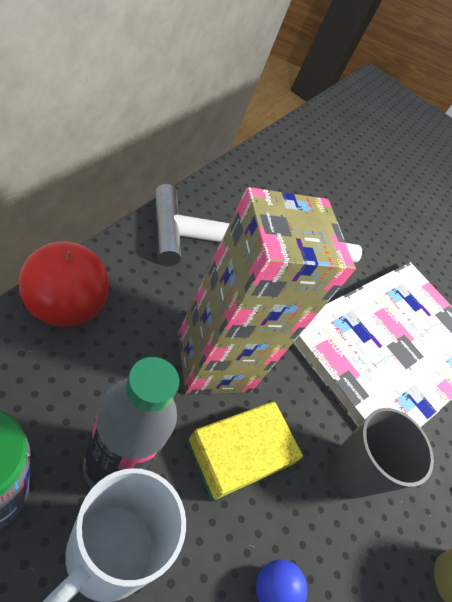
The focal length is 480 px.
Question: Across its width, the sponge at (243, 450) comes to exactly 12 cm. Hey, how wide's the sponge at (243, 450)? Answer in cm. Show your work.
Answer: True size = 12.0 cm (from the question)
So the width is 12.0 cm.
